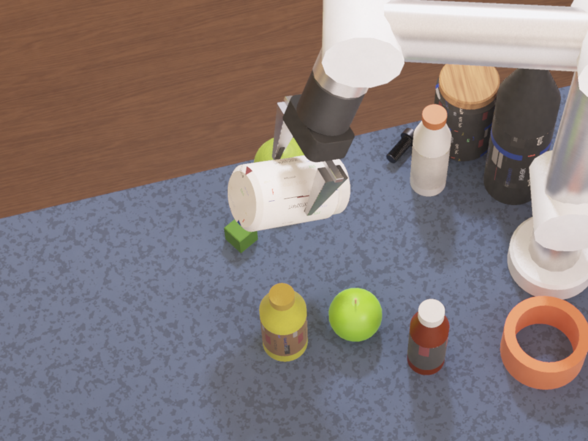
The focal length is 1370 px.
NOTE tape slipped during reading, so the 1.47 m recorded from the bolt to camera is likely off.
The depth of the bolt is 1.82 m.
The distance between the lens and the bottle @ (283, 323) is 1.61 m.
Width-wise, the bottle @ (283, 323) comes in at 0.05 m.
